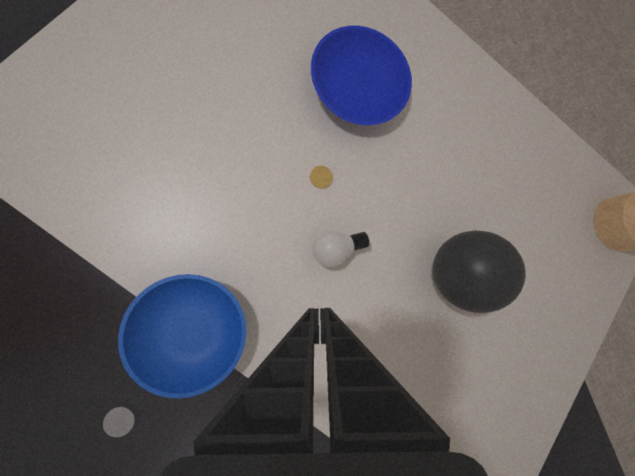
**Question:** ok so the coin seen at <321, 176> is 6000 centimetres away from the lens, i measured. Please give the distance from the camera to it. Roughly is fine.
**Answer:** Roughly 27 centimetres. The 6000 centimetres figure must have the wrong number or unit.

